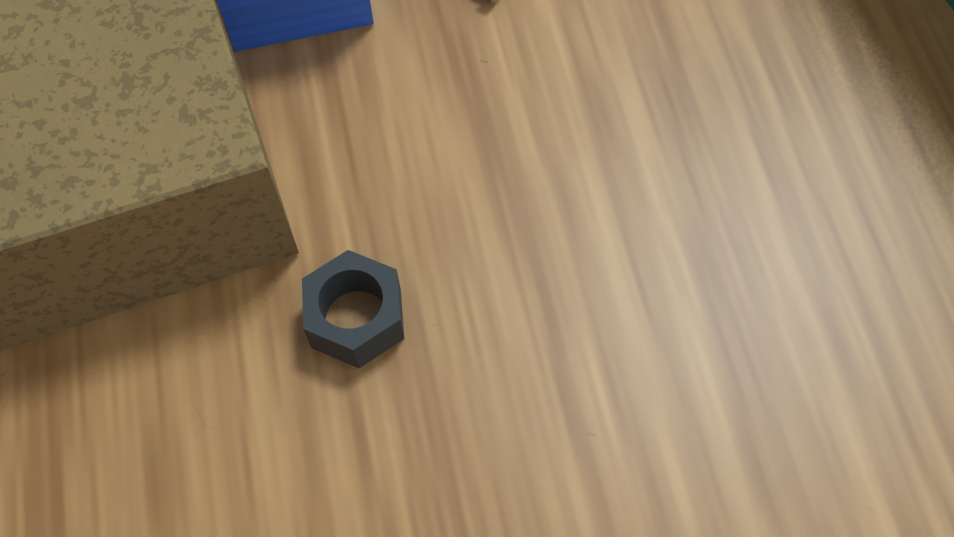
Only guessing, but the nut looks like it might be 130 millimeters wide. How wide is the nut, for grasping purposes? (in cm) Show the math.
Distance ≈ 21.7 cm
Opposite edges: (303, 313), (401, 305)
Size in the image = √((401 - 303)² + (313 - 305)²) = 98 px
Focal length ≈ 1090 px
Physical size = distance · size in the image / focal length = 21.7 · 98 / 1090 = 2.0 cm
